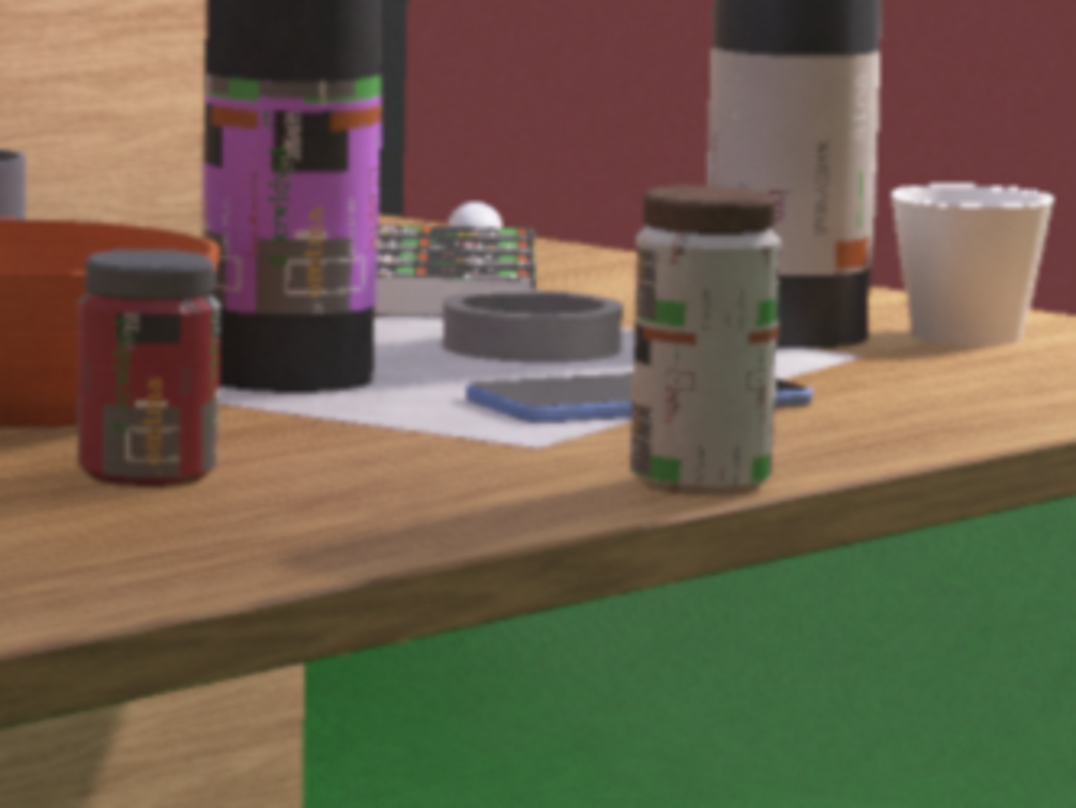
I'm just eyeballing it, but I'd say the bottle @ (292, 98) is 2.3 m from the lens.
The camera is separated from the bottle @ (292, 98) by 2.23 m.
